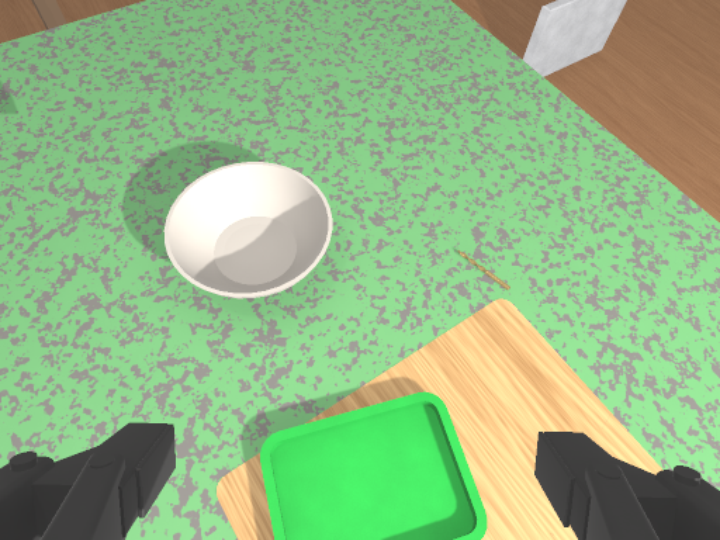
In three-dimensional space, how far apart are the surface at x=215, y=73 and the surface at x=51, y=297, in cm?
27.6 cm.
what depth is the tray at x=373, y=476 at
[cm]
32.9 cm.
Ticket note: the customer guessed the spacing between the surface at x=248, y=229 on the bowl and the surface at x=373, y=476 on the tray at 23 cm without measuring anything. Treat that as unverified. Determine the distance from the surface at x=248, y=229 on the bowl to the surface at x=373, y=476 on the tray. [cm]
21.6 cm.
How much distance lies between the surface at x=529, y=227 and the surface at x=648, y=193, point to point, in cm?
12.6 cm.
